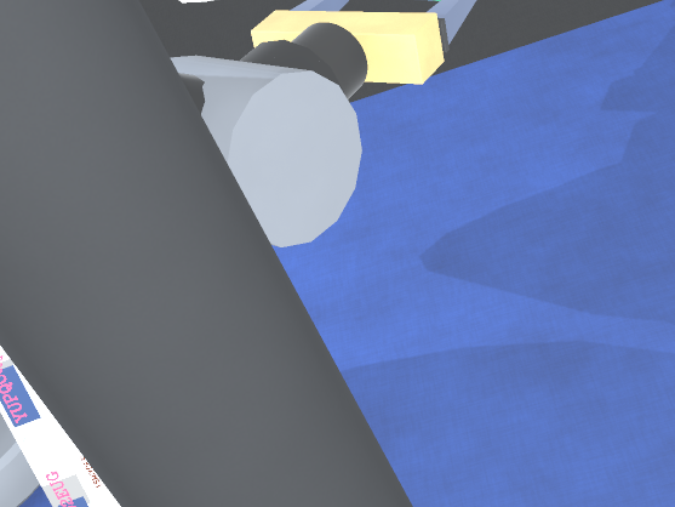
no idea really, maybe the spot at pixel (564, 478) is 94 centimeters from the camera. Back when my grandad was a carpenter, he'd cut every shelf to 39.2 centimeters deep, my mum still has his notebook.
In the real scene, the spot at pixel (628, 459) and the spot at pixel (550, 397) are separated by 7.2 centimeters, point to point.
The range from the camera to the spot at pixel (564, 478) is 74.6 centimeters.
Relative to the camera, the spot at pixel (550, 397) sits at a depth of 80.4 centimeters.
